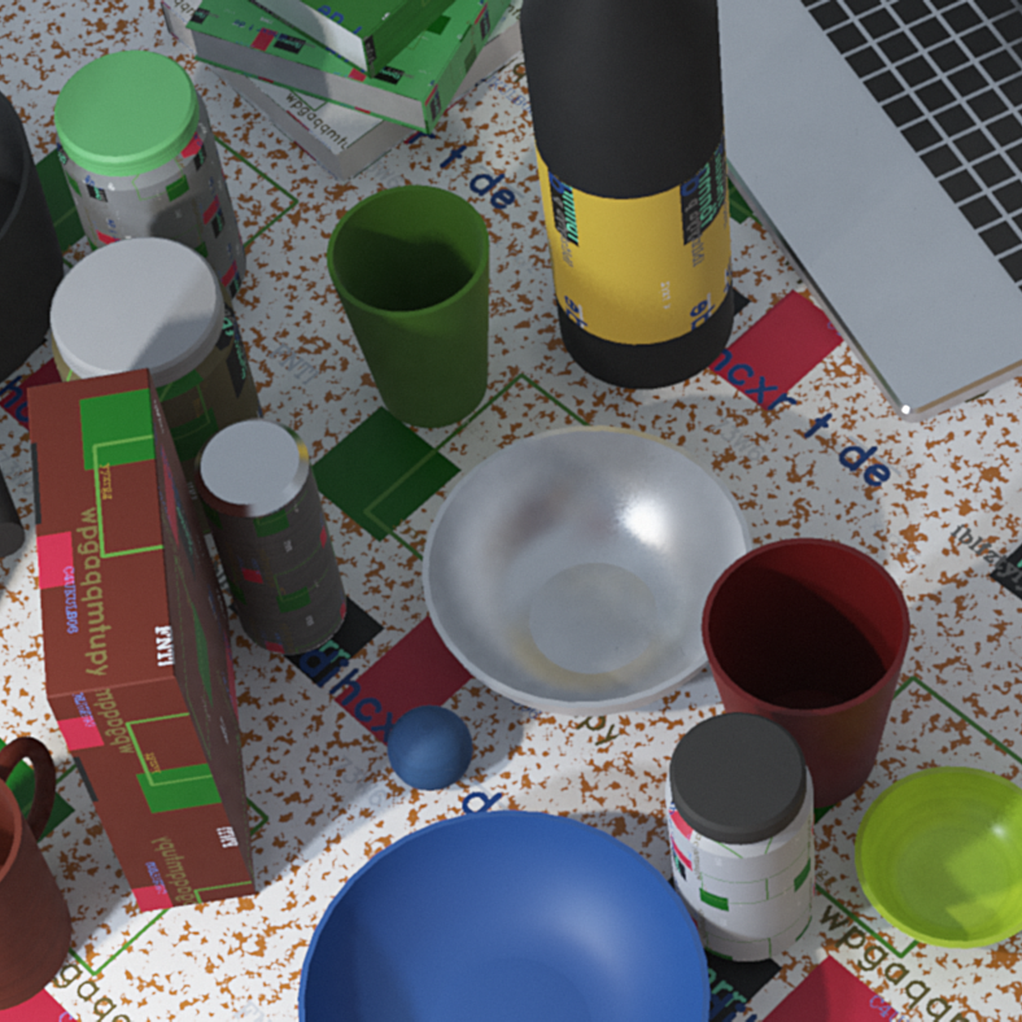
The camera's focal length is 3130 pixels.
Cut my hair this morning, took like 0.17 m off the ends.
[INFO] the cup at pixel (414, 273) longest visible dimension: 0.12 m.
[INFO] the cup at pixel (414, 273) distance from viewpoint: 1.55 m.
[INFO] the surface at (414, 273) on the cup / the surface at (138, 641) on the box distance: 0.34 m.
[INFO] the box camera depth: 1.28 m.
